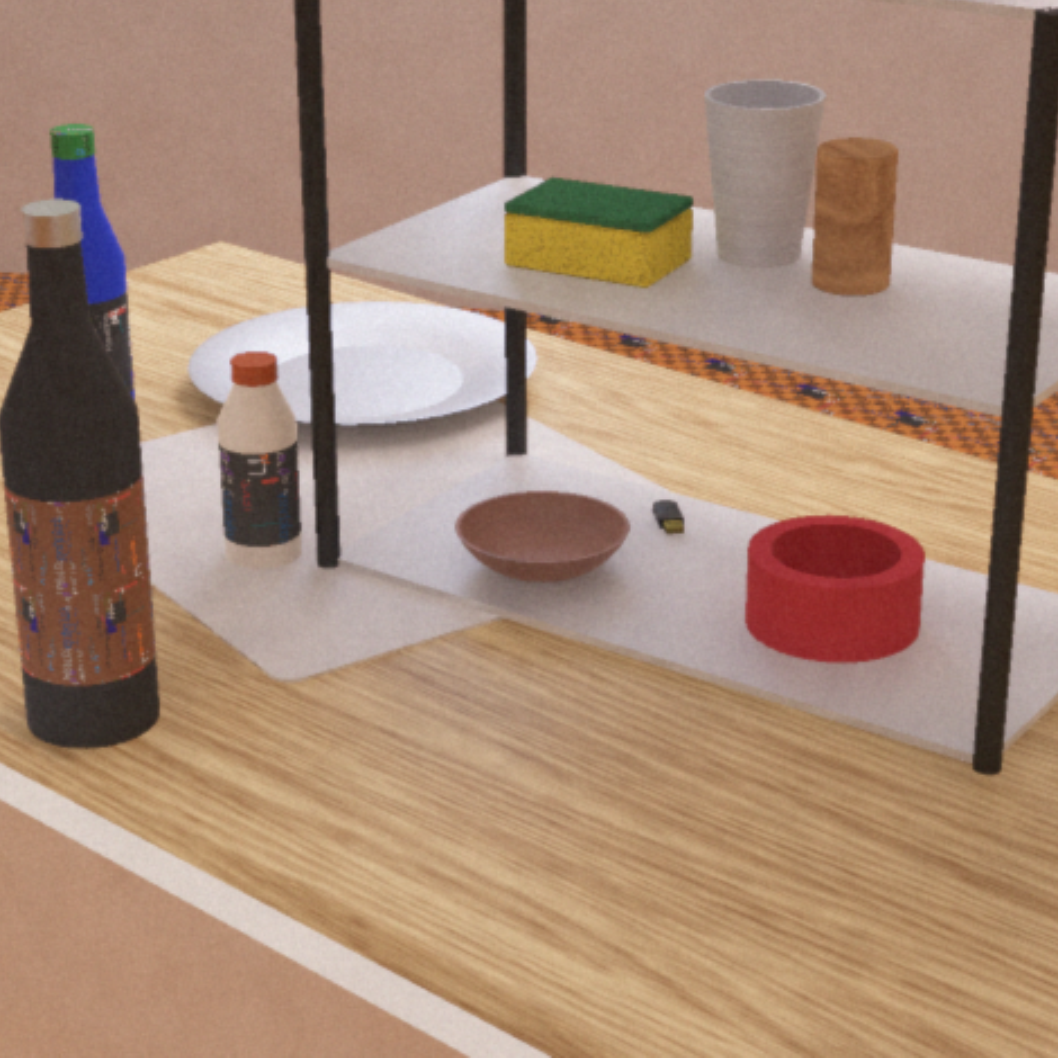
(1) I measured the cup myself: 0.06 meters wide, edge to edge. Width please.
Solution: 0.06 meters
